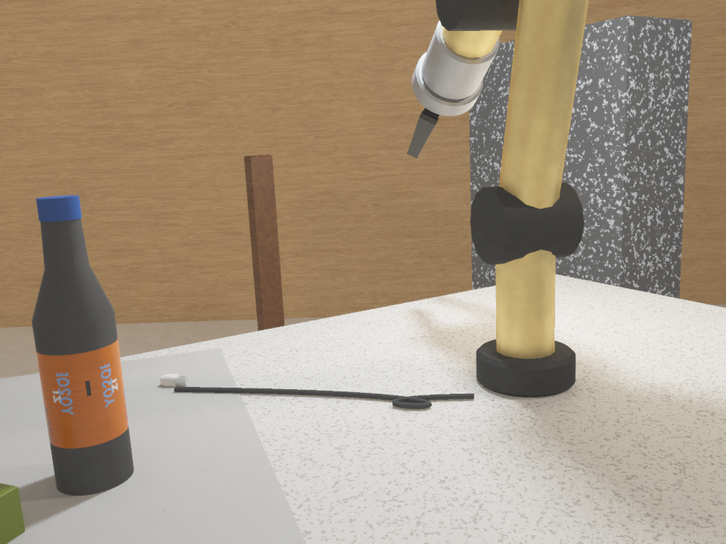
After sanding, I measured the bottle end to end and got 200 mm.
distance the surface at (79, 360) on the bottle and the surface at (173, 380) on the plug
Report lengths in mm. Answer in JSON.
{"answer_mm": 216}

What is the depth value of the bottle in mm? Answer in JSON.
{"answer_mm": 433}

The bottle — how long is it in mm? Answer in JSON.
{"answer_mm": 200}

